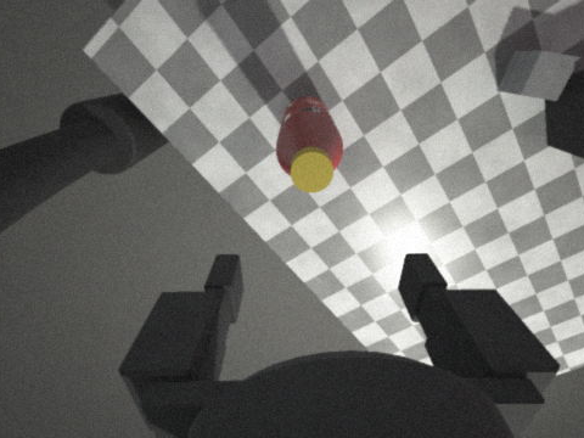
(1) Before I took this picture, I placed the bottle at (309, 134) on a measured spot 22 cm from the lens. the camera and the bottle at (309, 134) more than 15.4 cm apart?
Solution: yep
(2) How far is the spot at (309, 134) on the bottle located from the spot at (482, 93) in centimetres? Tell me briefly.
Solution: I get 25.8 cm.
